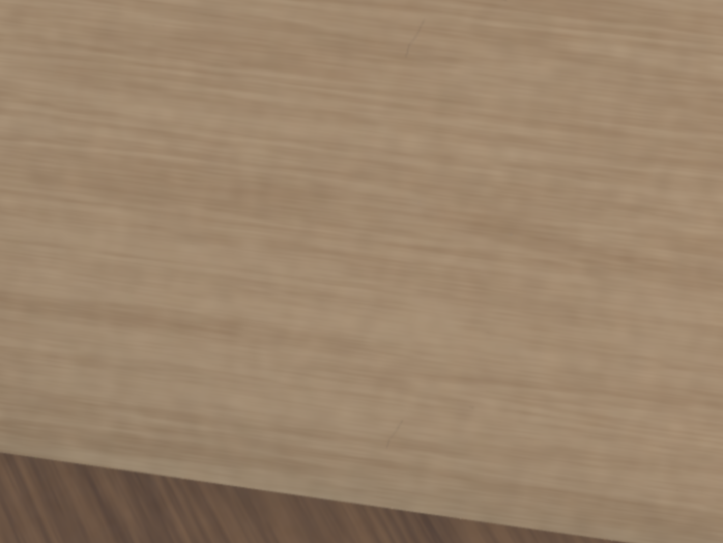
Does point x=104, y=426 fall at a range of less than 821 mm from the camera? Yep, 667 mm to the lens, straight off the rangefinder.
yes
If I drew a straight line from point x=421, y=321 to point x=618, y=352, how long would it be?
roughly 45 mm
